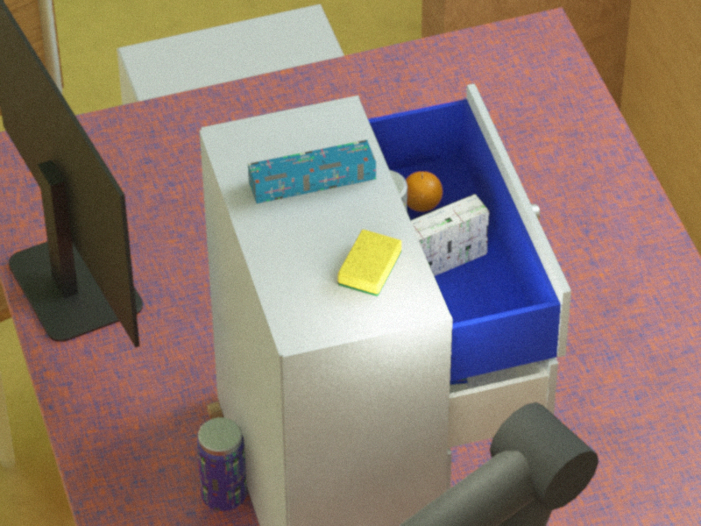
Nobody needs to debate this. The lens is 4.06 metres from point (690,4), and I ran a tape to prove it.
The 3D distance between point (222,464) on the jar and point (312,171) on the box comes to 0.42 metres.
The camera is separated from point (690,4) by 4.06 metres.
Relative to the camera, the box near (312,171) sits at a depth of 2.8 metres.
